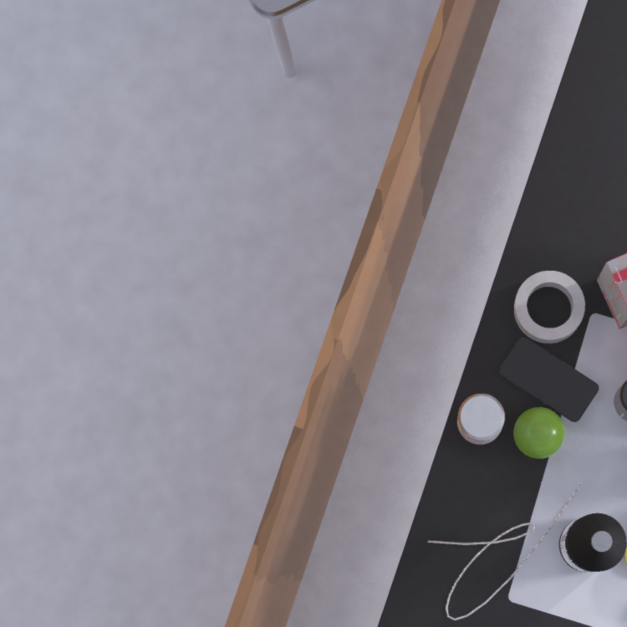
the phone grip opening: 0.07 meters
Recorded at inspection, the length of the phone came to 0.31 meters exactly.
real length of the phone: 0.31 meters
